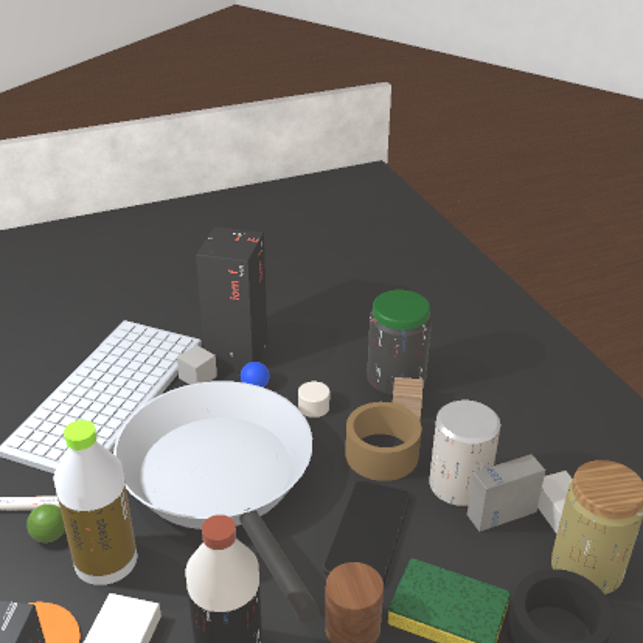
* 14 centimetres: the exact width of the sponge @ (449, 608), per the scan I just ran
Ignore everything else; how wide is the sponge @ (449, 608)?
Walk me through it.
Real size = 14.0 cm, as given
So the width is 14.0 cm.
